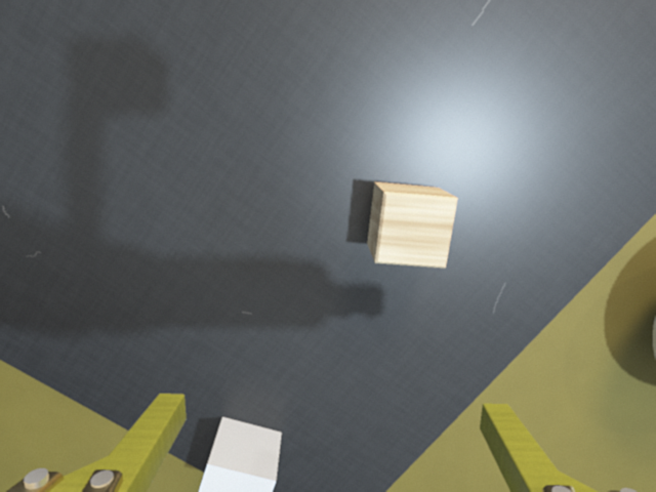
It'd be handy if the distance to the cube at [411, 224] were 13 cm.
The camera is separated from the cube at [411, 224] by 17 cm.
